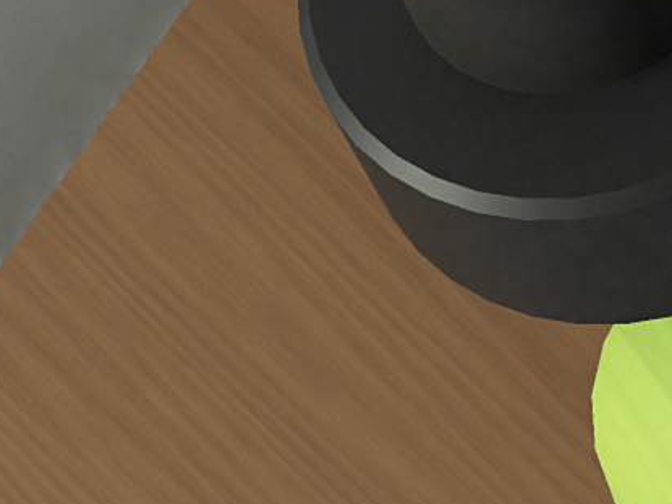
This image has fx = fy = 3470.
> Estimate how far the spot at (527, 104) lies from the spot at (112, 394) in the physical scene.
1299 mm.
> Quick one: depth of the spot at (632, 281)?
428 mm.
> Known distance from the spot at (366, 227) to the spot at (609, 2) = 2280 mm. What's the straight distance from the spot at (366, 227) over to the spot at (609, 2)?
2280 mm.
